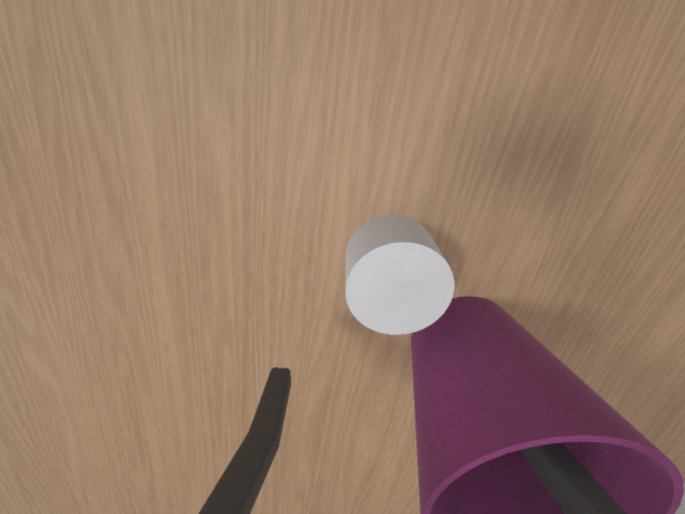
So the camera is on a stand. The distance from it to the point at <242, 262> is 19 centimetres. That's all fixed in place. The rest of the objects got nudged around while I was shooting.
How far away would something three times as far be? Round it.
That comes to 57 centimetres.
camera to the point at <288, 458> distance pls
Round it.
27 centimetres from the camera.
